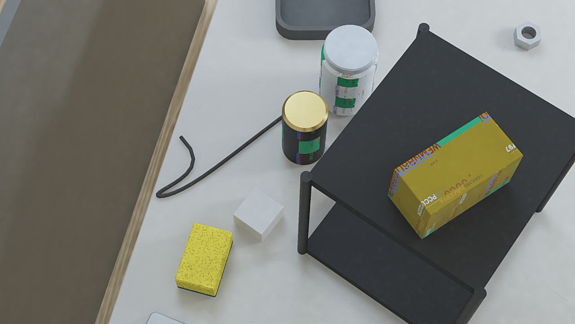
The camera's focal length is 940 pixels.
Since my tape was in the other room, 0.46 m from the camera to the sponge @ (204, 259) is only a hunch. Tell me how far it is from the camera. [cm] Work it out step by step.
Real span ≈ 6.3 cm
Opposite edges: (183, 253), (225, 266)
Span in the image = √((225 − 183)² + (266 − 253)²) = 44 px
Distance from the camera = focal length × real span ÷ span in the image = 940 × 6.3 ÷ 44 = 134.6 cm
